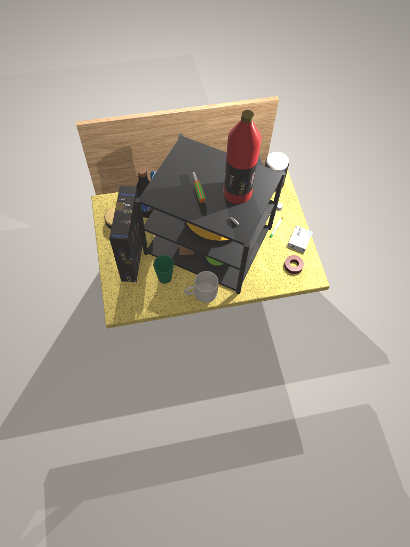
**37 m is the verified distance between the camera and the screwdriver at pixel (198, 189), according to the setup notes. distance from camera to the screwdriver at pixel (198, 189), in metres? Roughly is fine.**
I think there's been a mix-up: it looks like 1.5 m, not 37 m.

